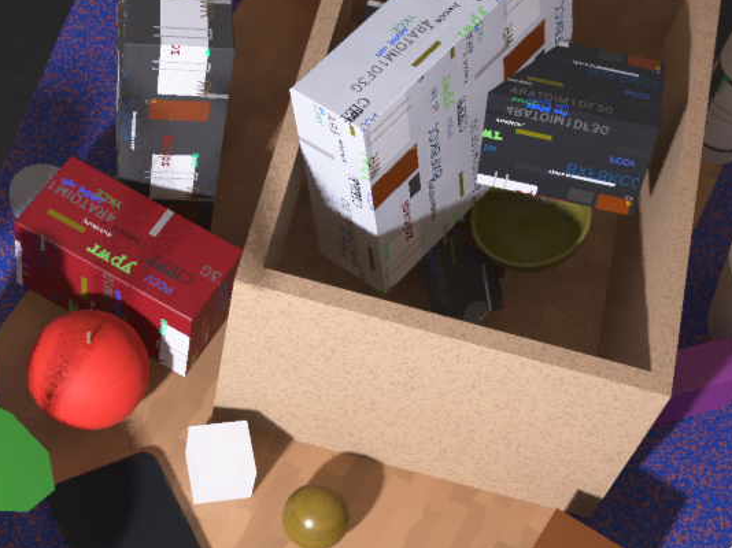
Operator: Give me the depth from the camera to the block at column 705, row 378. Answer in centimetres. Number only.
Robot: 109.2
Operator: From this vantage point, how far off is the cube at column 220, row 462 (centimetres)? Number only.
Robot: 100.2
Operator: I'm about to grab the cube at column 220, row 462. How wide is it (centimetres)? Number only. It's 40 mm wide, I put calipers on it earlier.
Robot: 4
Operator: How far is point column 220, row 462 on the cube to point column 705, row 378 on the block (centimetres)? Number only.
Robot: 33.5
